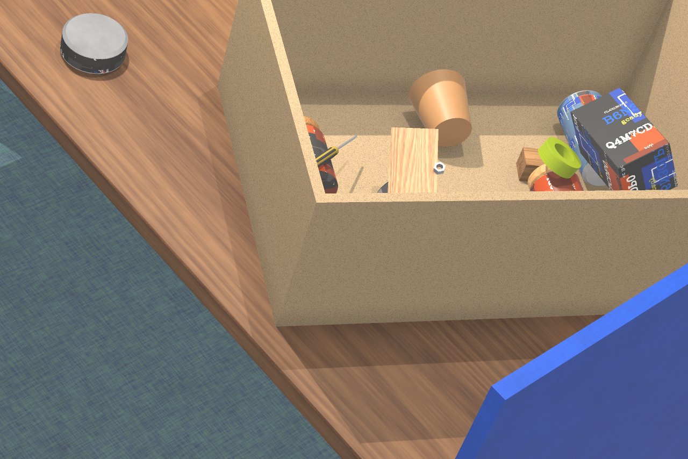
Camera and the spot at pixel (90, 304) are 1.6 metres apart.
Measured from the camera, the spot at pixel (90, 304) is 1.6 metres away.
